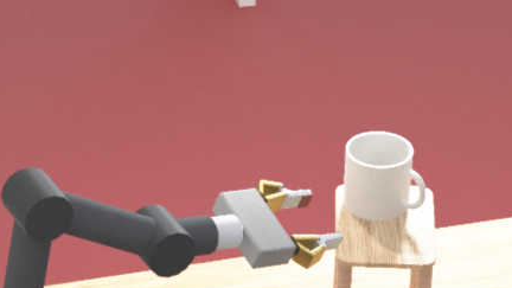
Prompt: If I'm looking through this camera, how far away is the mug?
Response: Its depth is about 3.56m.

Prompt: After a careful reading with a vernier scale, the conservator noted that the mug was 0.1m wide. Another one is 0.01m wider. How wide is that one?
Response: That would be 0.11m.

